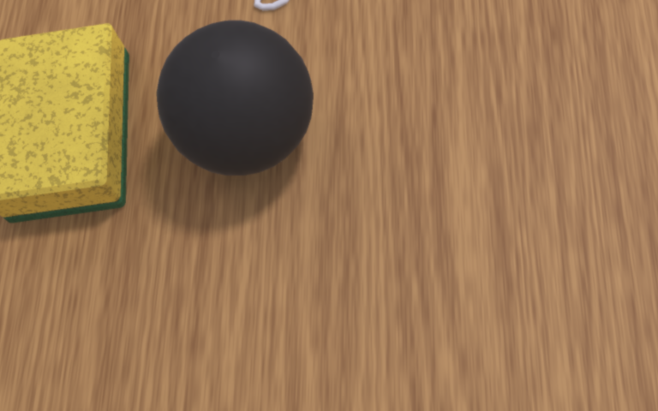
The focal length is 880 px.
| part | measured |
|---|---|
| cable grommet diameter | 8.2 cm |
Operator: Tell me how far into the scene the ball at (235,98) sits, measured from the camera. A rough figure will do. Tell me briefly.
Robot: Around 35 cm.
